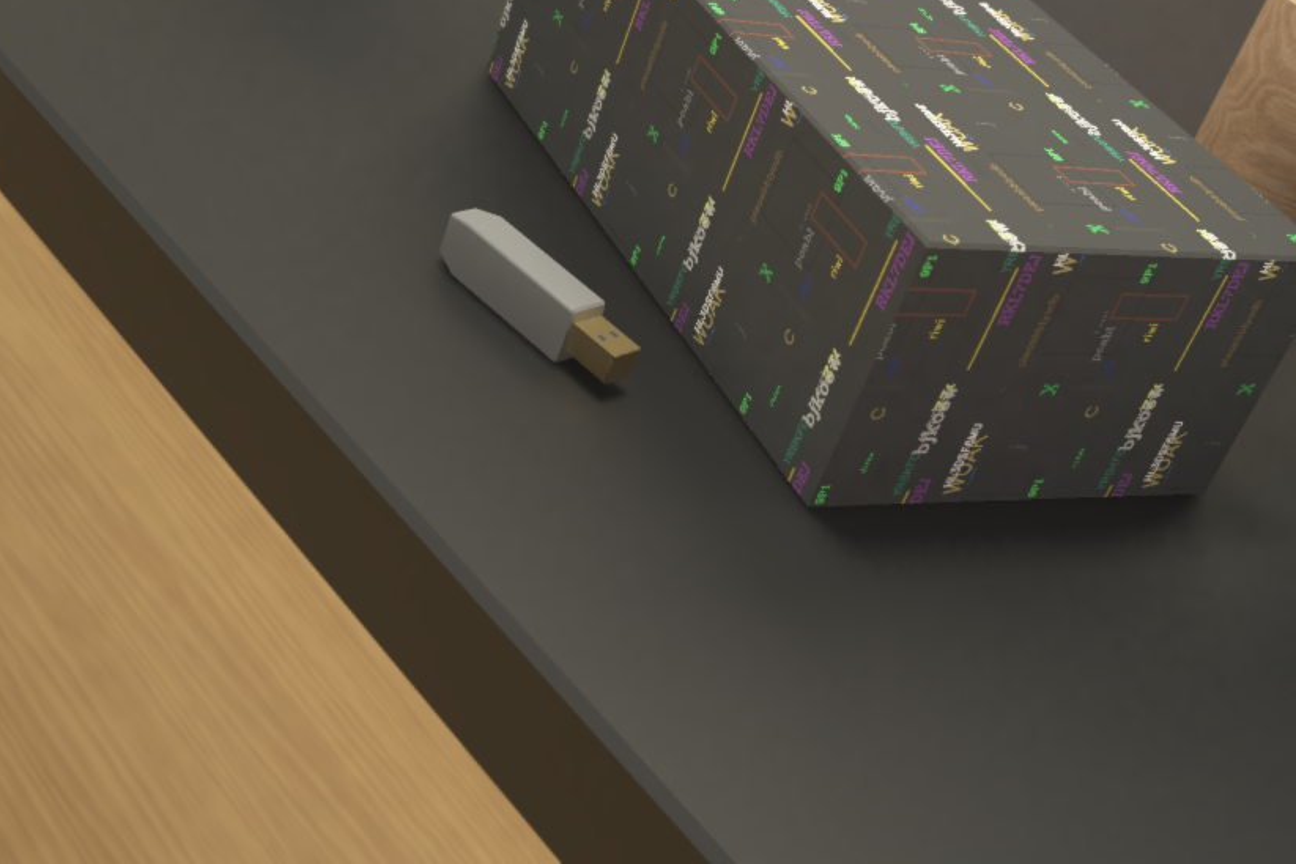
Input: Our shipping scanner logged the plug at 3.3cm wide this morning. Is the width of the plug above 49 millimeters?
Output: no
